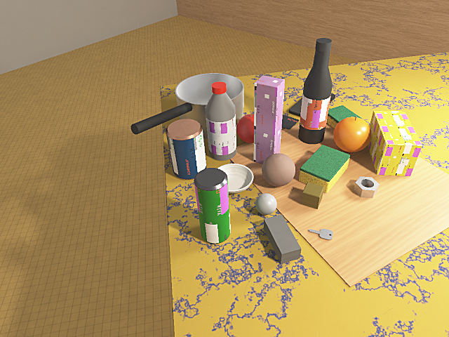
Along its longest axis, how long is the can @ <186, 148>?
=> Roughly 4.9 inches.
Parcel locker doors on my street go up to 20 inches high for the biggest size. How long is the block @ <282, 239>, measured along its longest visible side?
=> I make the block @ <282, 239> about 3.2 inches.
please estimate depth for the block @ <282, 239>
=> Somewhere near 22.6 inches.
